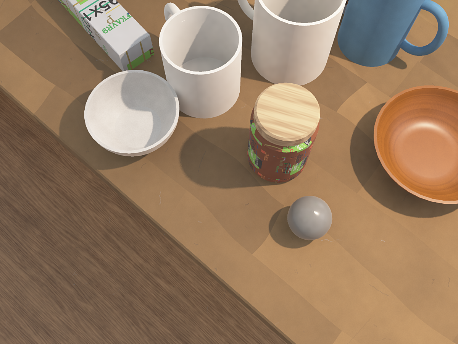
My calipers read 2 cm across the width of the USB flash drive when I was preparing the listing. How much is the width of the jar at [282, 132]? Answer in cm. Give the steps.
Depth ~ 44.1 cm
Edges: (250, 120), (313, 144)
Apparent size = sqrt((313 - 250)**2 + (144 - 120)**2) = 67 px
Focal length ~ 490 px
Physical size = depth * apparent size / focal length = 44.1 * 67 / 490 = 6.0 cm
